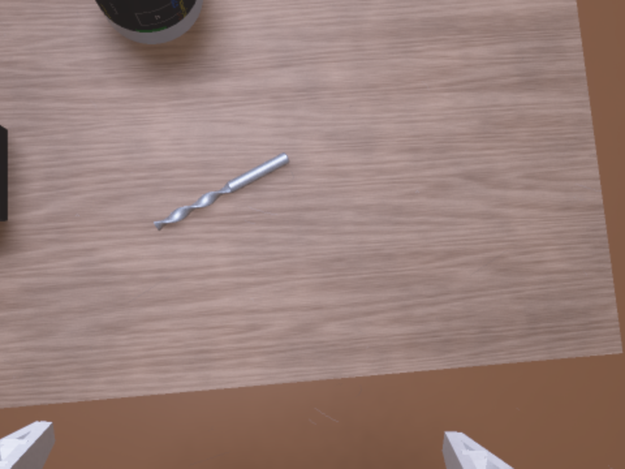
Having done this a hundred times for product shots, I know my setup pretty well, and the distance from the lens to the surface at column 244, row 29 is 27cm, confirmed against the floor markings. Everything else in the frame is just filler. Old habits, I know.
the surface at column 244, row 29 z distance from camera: 27cm.
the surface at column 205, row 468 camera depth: 24.9cm.
